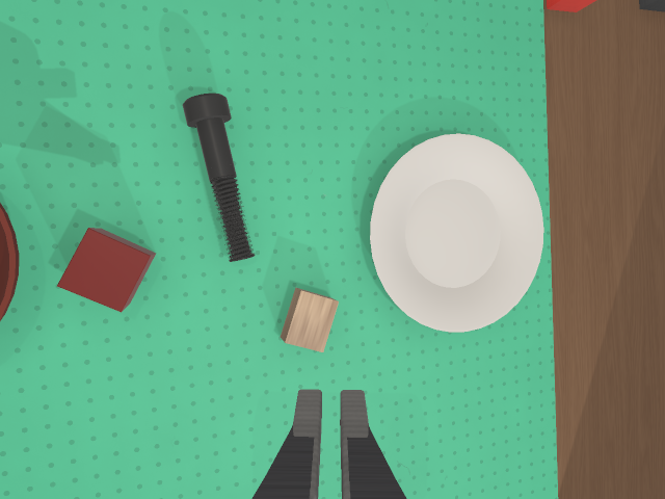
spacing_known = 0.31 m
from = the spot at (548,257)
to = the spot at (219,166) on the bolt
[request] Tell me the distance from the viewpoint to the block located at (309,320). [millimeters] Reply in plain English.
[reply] That's 335 mm.
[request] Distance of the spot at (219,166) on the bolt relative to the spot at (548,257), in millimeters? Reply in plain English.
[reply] 310 mm
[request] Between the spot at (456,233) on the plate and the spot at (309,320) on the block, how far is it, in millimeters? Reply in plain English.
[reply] 152 mm
